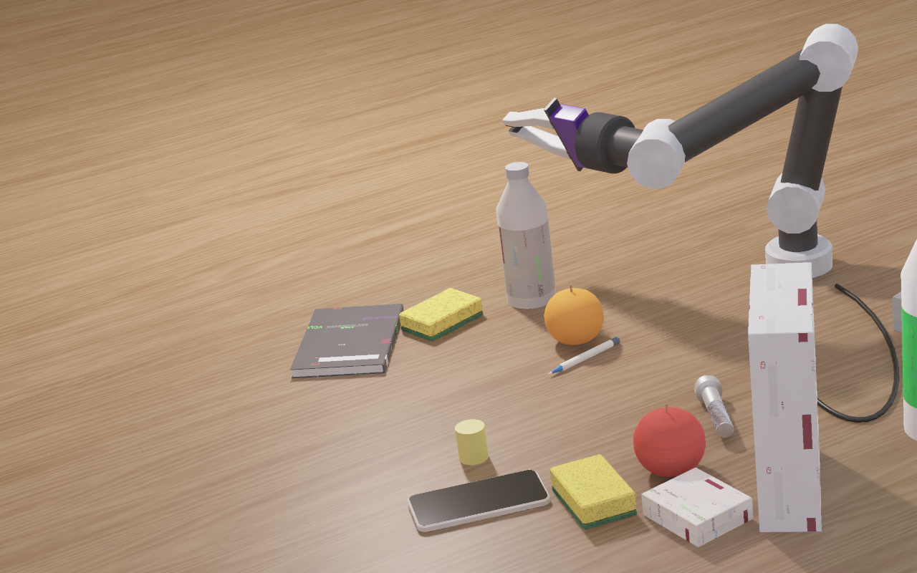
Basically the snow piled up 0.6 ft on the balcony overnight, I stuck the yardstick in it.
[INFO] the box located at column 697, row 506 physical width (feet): 0.3
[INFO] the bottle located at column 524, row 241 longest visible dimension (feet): 0.6
